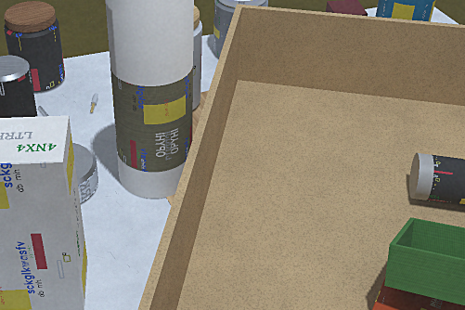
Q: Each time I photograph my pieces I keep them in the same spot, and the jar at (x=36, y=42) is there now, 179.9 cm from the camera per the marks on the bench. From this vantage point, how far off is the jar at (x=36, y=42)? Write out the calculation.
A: Depth = 179.9 cm (as stated)
There's nothing to calculate: the depth is 179.9 cm.
